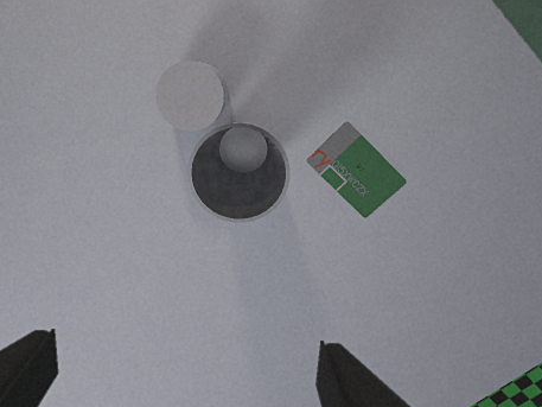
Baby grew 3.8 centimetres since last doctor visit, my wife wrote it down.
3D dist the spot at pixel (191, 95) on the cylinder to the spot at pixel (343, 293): 26.2 centimetres
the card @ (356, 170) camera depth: 39.5 centimetres
